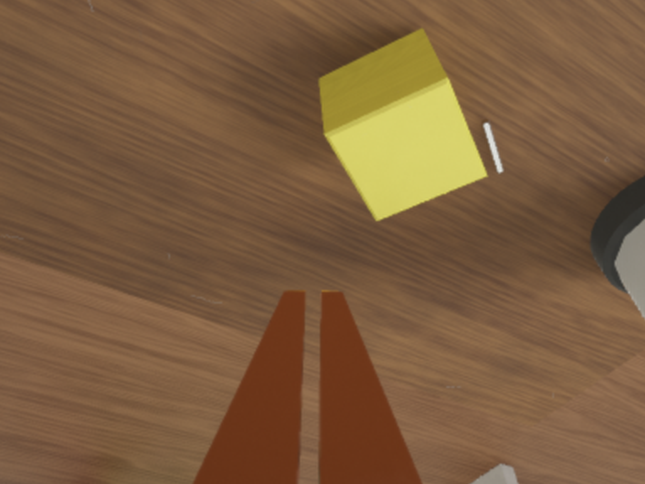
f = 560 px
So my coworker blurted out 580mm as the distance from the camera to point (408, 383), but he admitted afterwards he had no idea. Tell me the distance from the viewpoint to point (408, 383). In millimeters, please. Approx. 426mm
